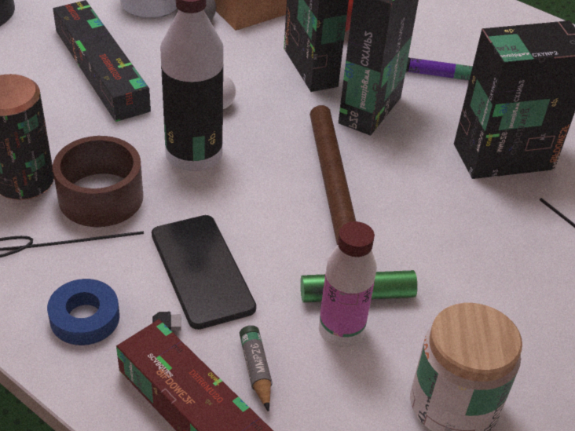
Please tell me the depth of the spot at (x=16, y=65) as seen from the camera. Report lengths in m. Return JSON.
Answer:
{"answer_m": 1.159}
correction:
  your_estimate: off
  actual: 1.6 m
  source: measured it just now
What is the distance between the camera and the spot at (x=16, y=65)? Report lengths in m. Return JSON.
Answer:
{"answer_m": 1.6}
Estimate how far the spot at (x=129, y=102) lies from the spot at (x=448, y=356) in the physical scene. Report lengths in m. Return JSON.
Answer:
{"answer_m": 0.717}
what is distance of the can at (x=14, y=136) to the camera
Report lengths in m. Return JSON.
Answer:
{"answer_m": 1.273}
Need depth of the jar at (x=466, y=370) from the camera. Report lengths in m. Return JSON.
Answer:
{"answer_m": 1.019}
